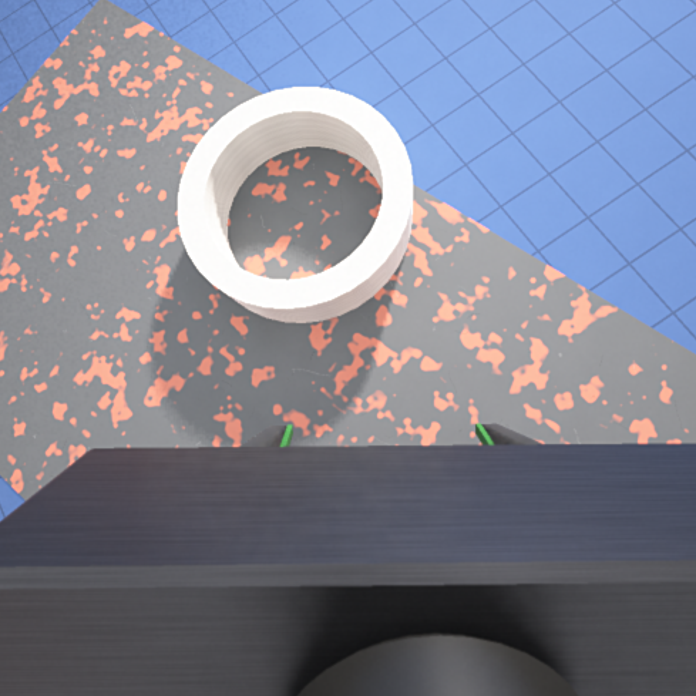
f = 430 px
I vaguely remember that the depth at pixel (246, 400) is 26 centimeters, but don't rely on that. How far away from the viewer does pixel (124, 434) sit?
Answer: 19.4 centimeters
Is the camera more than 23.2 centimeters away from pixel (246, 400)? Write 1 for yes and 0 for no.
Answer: 0
